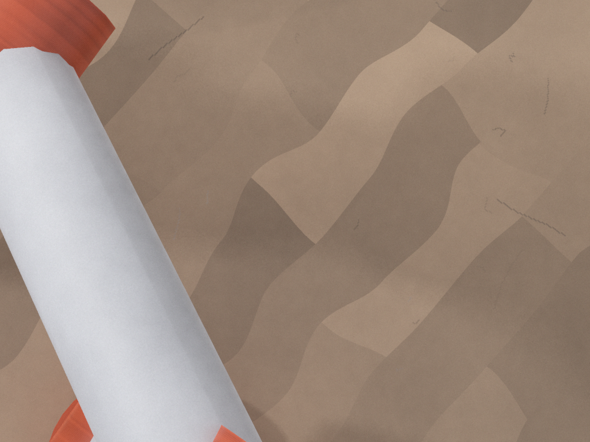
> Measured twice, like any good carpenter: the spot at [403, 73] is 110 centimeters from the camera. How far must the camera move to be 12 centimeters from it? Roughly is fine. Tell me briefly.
It works out to 98 centimeters.
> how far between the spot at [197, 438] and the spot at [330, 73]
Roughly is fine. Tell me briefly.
Straight line: 39 centimeters.
